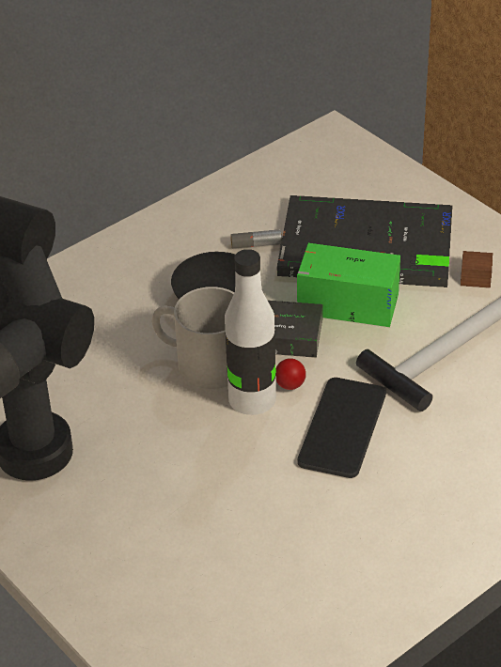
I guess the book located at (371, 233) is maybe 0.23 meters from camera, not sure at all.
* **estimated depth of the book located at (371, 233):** 2.19 meters
